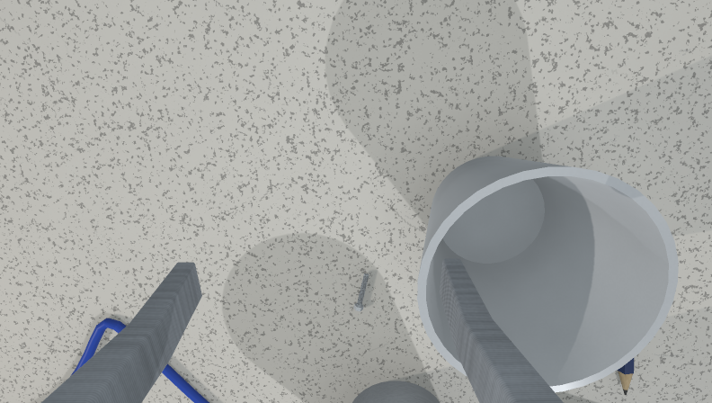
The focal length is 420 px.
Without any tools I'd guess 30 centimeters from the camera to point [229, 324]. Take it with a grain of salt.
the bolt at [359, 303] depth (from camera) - 23.8 centimeters
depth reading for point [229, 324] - 25.2 centimeters
